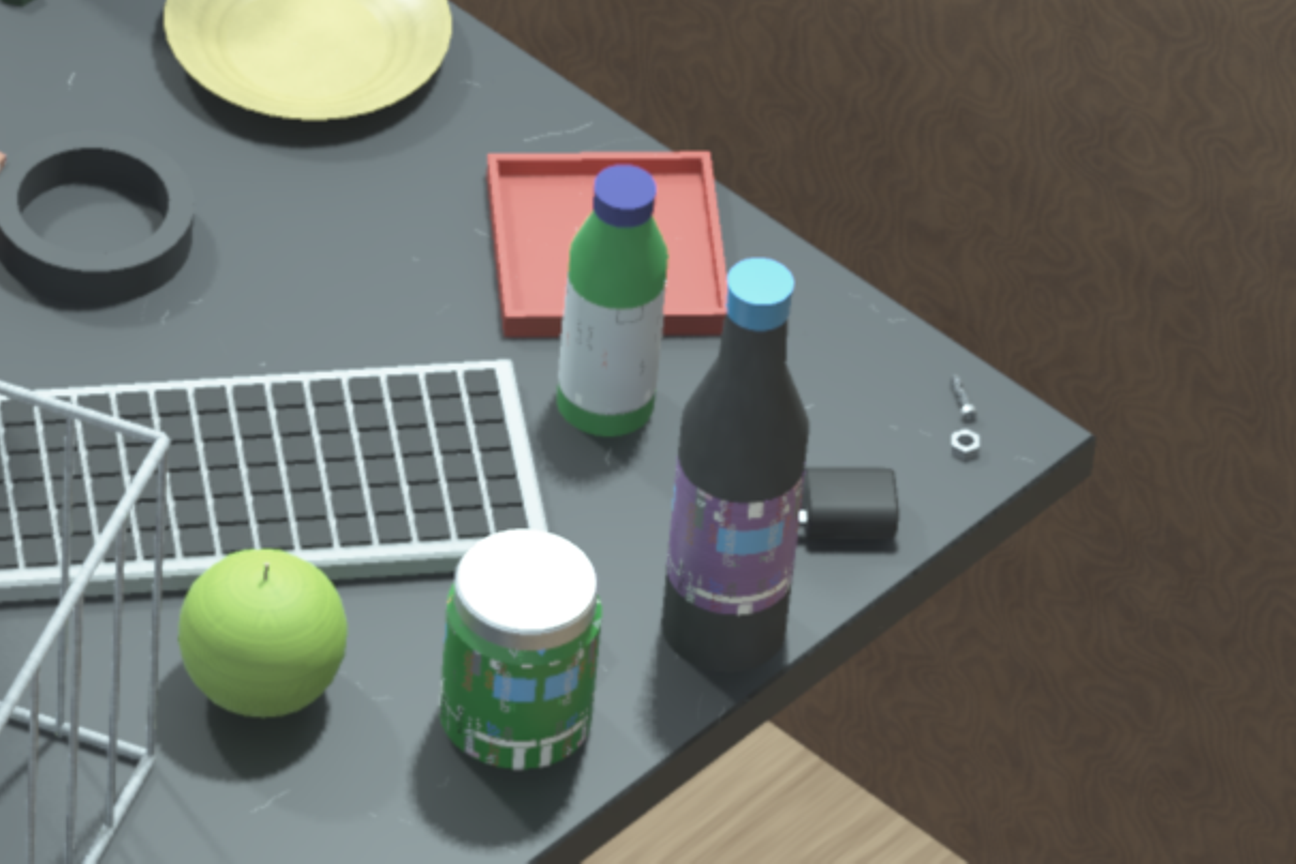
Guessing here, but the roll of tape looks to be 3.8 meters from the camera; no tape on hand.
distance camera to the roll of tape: 4.53 meters.
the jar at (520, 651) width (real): 0.07 meters.
